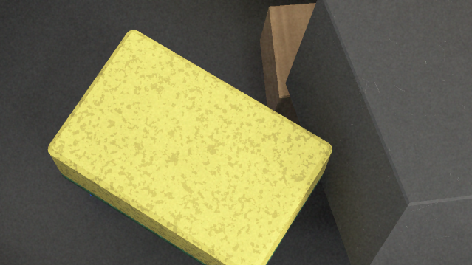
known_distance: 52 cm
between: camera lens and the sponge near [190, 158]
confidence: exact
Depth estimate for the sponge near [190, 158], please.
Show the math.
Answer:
Depth ~ 52.0 cm, as given
No estimate is needed, so the answer is 52.0 cm.
